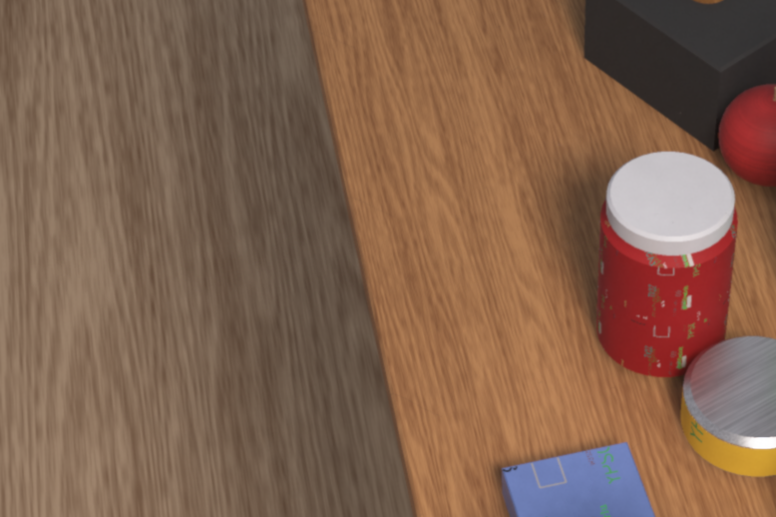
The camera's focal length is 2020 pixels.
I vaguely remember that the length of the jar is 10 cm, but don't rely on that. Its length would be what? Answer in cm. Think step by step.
Distance from the camera ≈ 118.6 cm
Edge pixels: (659, 376), (673, 151)
Span in the image = √((673 - 659)² + (376 - 151)²) = 225 px
Physical span = distance from the camera · span in the image / focal length = 118.6 · 225 / 2020 = 13.2 cm
